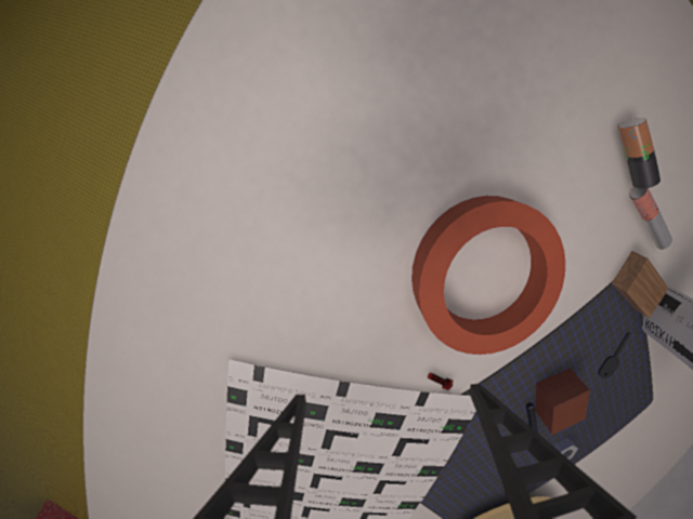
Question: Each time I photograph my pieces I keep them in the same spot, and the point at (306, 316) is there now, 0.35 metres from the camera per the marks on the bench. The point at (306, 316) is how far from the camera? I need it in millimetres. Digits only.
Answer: 350

